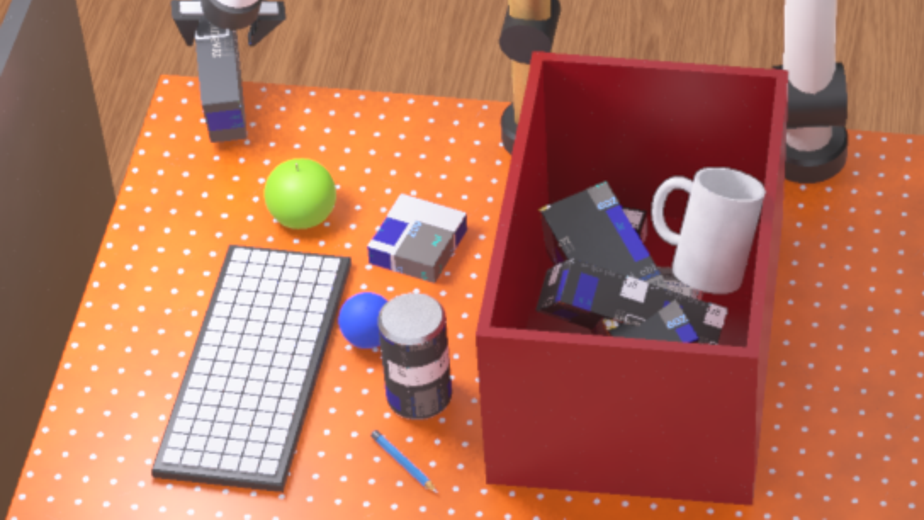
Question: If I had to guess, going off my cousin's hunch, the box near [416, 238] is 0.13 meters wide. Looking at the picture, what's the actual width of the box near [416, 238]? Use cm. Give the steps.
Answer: Distance ≈ 290.0 cm
Edges: (380, 227), (453, 249)
Size in the image = √((453 - 380)² + (249 - 227)²) = 76 px
Focal length ≈ 2790 px
Actual size = distance × size in the image / focal length = 290.0 × 76 / 2790 = 7.9 cm
